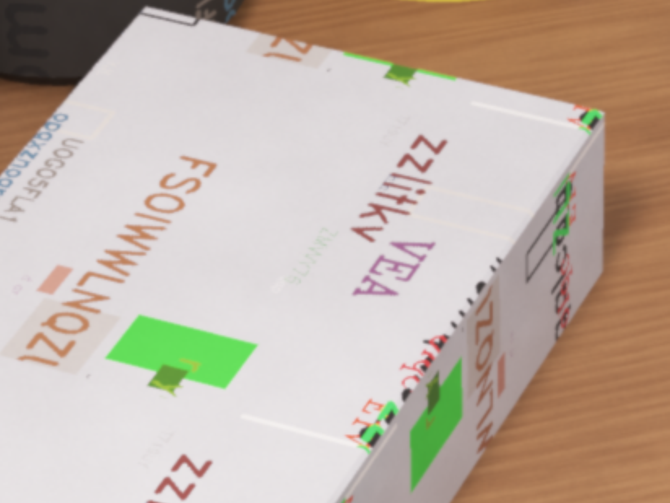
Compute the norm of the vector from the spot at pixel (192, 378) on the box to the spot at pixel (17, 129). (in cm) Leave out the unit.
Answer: 13.5
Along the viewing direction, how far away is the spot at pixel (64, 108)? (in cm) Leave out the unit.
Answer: 81.5
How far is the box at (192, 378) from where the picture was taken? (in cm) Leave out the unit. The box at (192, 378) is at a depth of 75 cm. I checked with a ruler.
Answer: 75
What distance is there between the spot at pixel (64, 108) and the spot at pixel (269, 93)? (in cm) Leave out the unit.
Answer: 3.6
